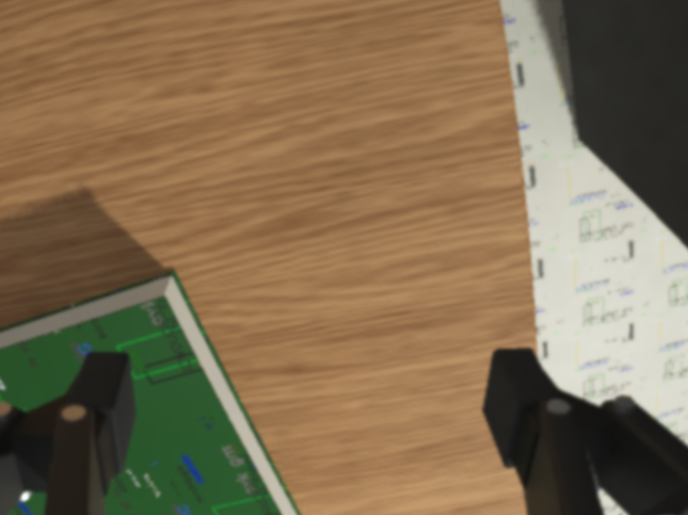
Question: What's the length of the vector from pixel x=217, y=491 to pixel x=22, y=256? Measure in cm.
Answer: about 12.9 centimetres

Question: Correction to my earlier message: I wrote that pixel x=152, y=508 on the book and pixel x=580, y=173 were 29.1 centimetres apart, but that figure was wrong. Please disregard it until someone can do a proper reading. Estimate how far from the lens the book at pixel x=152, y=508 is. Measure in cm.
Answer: about 31.2 centimetres

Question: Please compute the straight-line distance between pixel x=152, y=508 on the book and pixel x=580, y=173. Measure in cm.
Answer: about 95.6 centimetres

